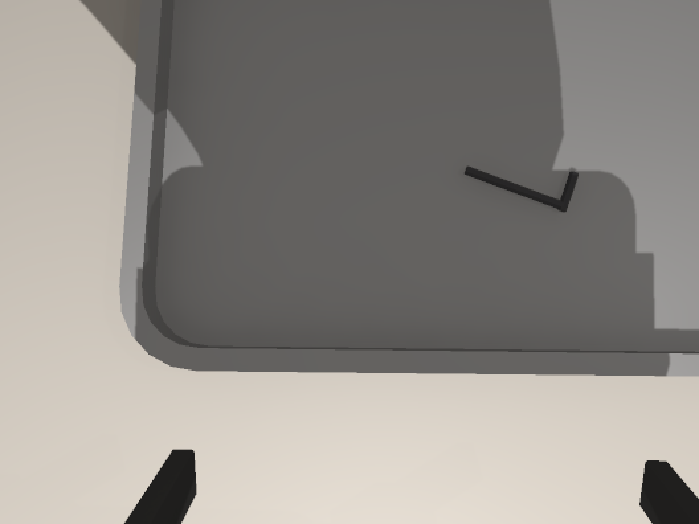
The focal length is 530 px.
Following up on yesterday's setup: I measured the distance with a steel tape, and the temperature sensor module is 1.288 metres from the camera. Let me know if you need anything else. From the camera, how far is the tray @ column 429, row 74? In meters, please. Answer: 0.18
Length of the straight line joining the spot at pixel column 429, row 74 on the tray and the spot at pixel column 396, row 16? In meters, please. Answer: 0.024
